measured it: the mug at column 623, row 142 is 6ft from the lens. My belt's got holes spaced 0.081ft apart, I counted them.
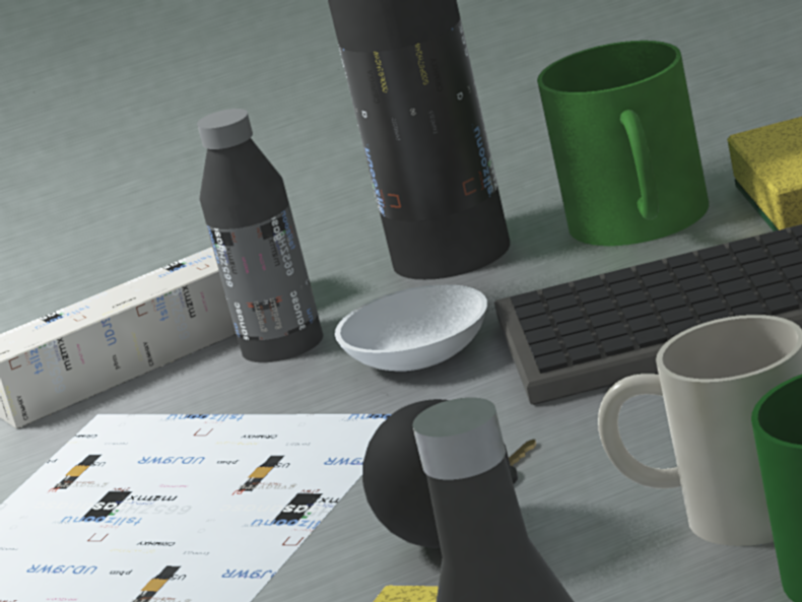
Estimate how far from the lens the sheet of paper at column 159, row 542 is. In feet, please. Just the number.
5.2
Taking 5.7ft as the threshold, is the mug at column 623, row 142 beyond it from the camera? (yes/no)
Yes
